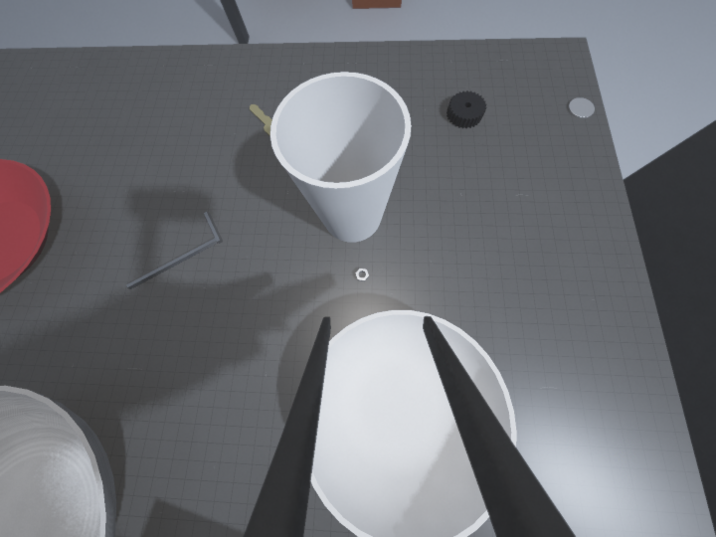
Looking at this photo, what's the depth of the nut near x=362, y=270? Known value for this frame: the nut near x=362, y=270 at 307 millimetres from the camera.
307 millimetres
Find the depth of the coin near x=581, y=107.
357 millimetres
